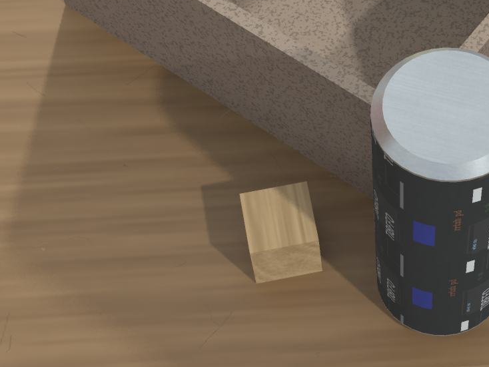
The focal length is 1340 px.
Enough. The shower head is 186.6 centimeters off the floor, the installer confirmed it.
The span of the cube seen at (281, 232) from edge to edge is 2.8 centimeters.
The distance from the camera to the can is 44 centimeters.
